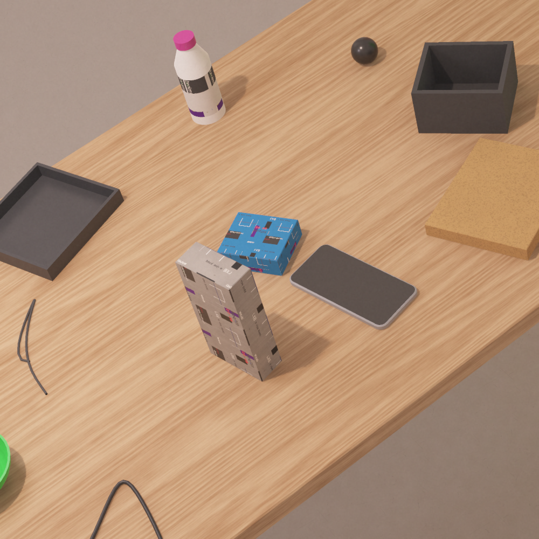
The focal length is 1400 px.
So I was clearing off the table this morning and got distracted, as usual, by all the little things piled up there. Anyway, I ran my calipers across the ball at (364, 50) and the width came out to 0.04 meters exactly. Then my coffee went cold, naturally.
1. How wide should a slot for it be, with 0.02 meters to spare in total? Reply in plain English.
Going by the figure you gave, it's 0.06 meters.
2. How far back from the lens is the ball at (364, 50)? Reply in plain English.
2.1 meters.
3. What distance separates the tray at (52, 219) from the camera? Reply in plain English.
That's 2.04 meters.
